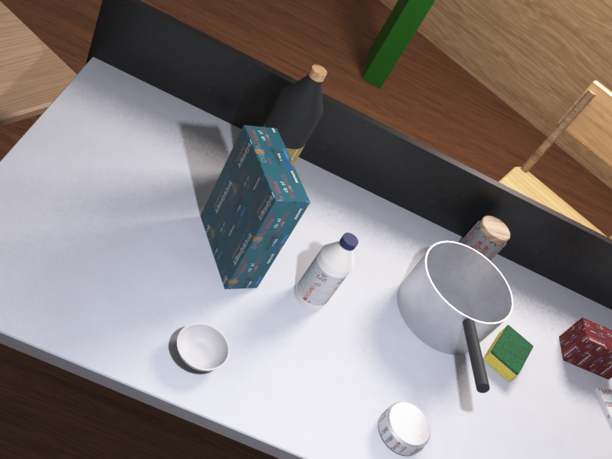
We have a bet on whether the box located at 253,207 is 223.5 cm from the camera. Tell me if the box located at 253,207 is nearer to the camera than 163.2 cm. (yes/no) yes
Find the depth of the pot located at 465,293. 149 cm
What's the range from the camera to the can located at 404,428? 115.7 cm
